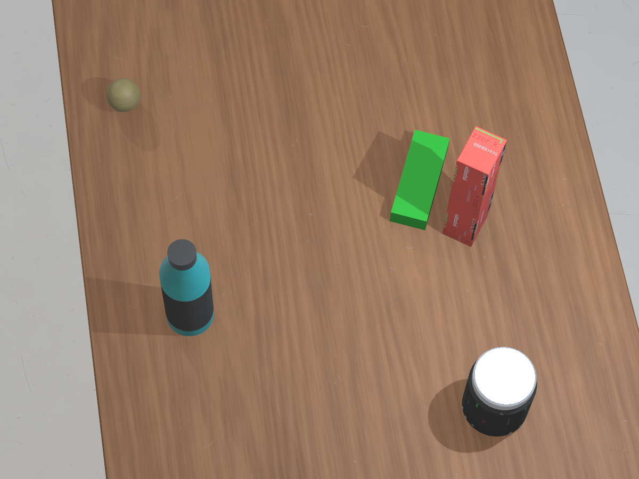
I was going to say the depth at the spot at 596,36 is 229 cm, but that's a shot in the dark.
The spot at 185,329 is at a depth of 186 cm.
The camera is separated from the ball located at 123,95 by 196 cm.
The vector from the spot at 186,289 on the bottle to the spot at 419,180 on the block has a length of 33 cm.
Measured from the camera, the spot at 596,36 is 284 cm away.
